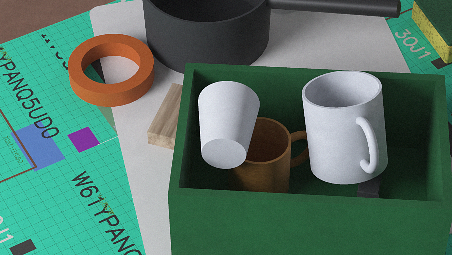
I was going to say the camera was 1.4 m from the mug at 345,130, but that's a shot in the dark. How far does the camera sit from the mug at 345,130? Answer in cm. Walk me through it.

True size ≈ 13.2 cm
Edge pixels: (340, 70), (349, 183)
Size in pixels = √((349 - 340)² + (183 - 70)²) = 113 px
Focal length ≈ 1210 px
Distance = focal length · true size / size in pixels = 1210 · 13.2 / 113 = 141.3 cm
